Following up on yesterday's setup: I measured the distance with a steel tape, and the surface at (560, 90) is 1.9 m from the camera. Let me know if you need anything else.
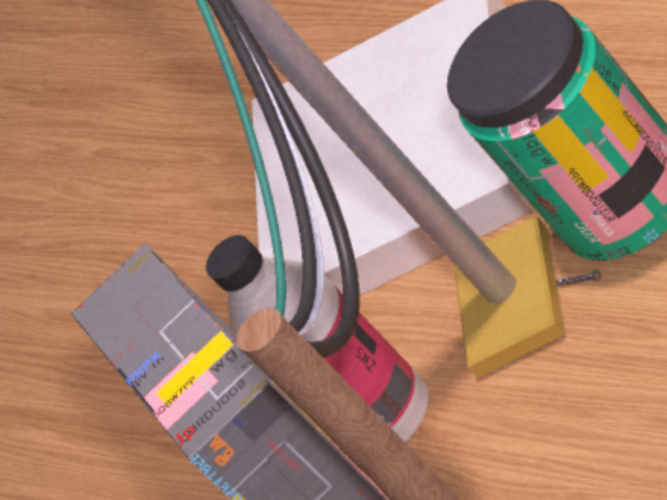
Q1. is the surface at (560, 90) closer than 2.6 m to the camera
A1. Yep

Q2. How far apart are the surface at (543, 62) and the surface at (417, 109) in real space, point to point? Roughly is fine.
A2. Around 0.2 m

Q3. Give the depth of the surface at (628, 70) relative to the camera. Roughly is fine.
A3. Around 2.1 m

